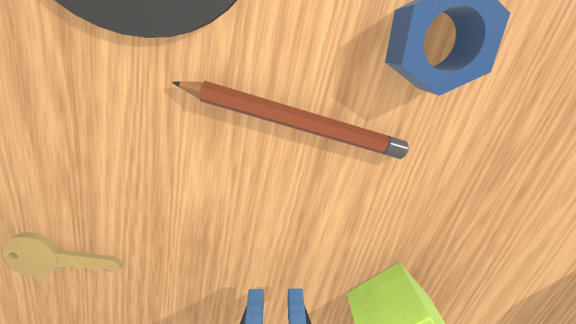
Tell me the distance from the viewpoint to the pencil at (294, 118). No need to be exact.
approx. 4 in

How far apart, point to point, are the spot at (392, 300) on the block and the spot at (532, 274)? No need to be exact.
approx. 3 in

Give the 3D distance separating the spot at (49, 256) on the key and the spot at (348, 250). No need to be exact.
approx. 6 in

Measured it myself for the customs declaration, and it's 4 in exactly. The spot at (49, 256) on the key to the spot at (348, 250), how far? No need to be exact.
4 in

